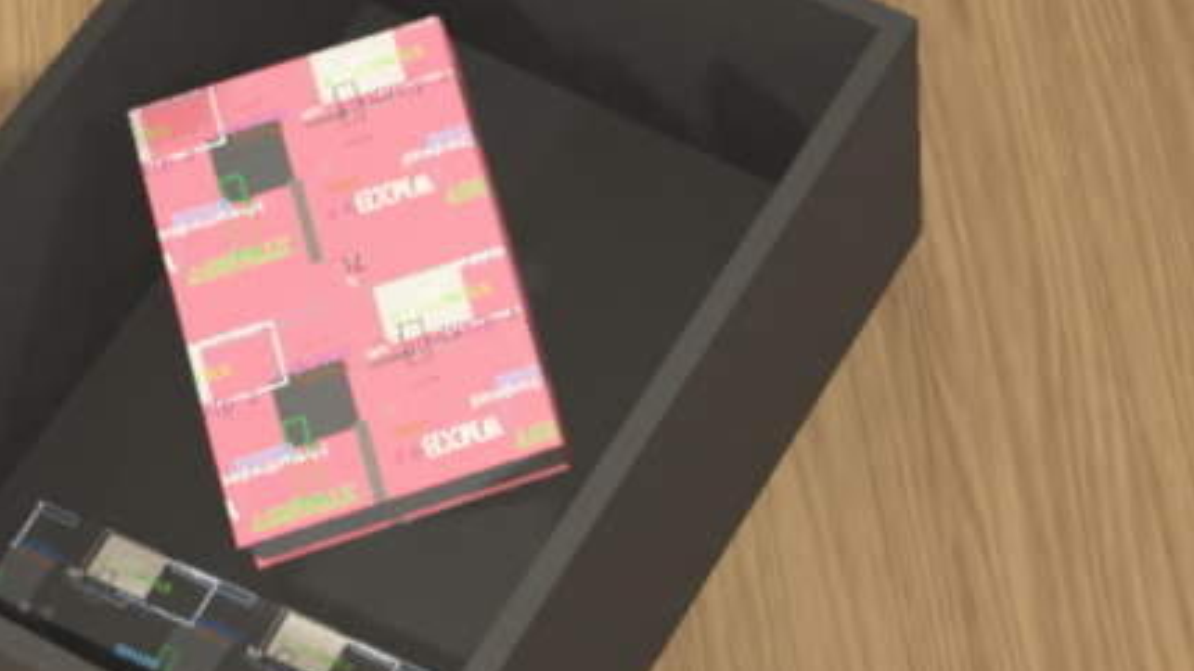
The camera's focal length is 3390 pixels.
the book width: 13 cm
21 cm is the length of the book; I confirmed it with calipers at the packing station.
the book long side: 21 cm
